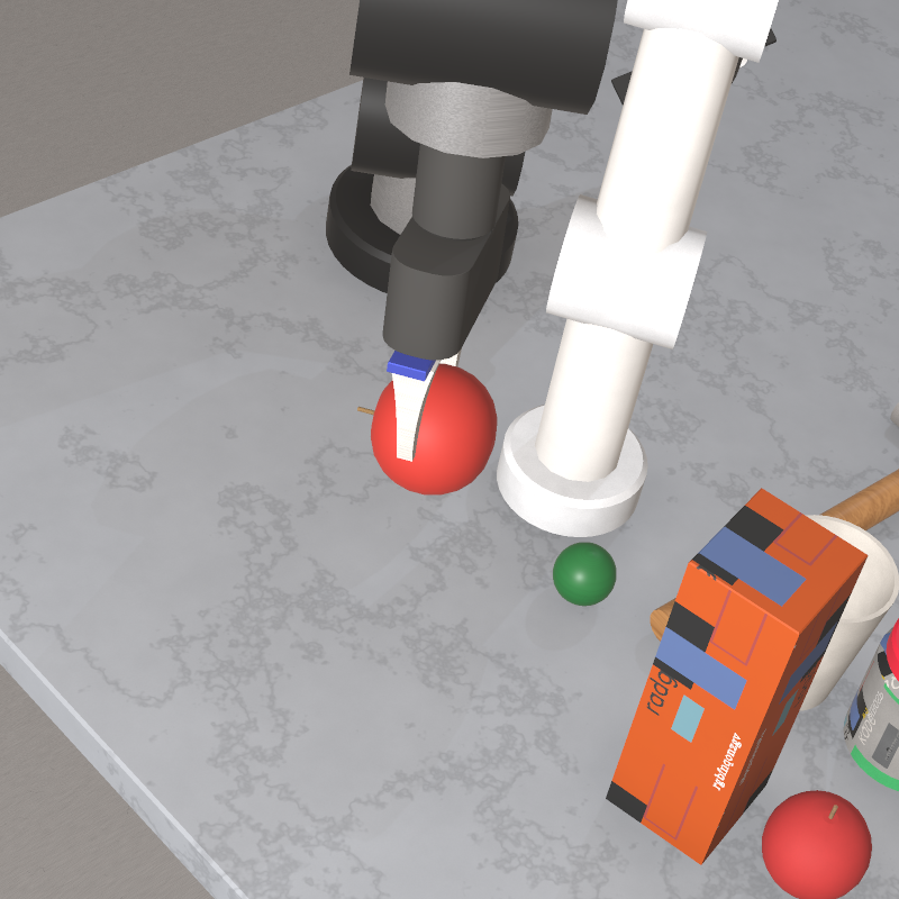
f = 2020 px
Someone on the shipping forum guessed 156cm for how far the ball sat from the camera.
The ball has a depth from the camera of 123cm.
